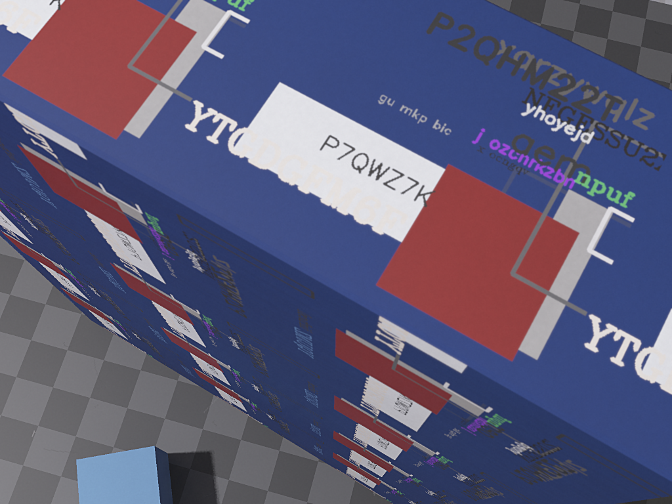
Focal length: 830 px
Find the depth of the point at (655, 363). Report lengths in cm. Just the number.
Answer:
11.2
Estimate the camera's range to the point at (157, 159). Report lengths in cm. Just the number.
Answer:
12.2
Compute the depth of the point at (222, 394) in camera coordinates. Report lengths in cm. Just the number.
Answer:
36.4
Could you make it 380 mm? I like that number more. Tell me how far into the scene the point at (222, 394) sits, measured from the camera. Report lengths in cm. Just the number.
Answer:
36.4
